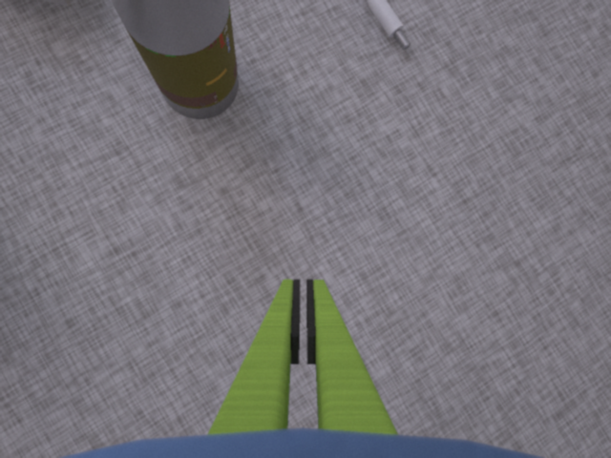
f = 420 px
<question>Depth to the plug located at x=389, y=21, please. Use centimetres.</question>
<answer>24 centimeters</answer>
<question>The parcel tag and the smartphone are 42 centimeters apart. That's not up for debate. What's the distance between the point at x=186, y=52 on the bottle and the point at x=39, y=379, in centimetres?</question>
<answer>17.2 centimeters</answer>
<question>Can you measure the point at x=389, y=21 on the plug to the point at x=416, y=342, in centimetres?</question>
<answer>18 centimeters</answer>
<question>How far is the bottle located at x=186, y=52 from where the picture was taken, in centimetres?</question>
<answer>16.3 centimeters</answer>
